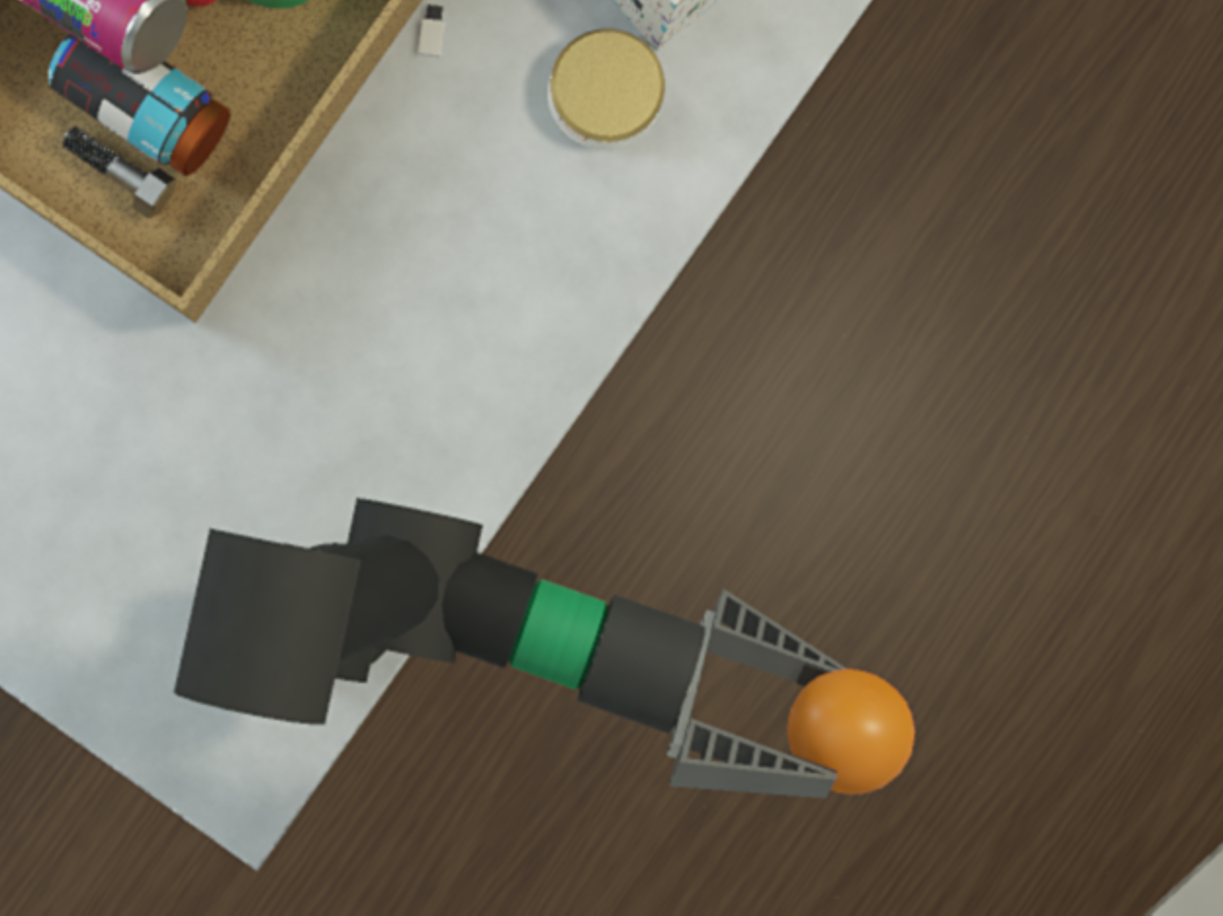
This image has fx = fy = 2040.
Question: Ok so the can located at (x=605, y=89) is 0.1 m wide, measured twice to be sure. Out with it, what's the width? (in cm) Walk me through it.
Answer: True span ≈ 10.0 cm (as stated)
No estimate is needed, so the answer is 10.0 cm.
